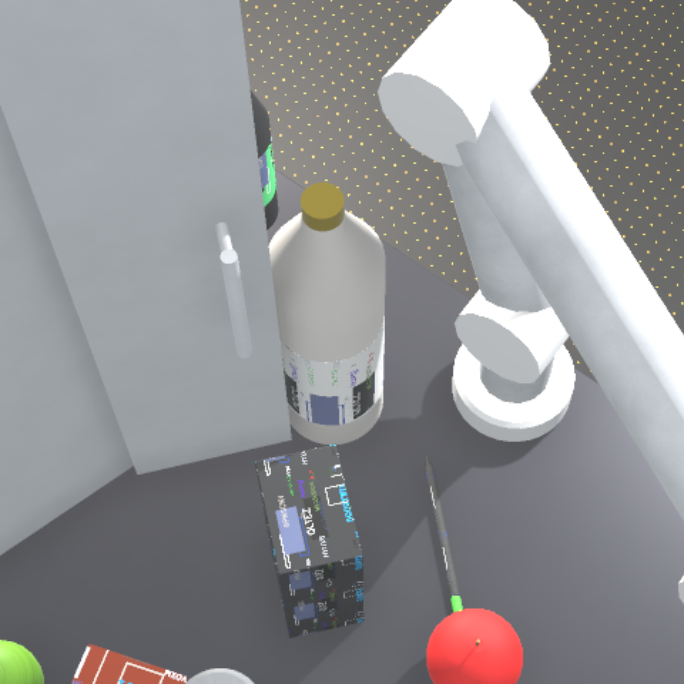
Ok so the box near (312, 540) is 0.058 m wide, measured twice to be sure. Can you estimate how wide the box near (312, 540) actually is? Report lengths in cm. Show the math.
Real size ≈ 5.8 cm (your figure)
There's nothing to calculate: the width is 5.8 cm.
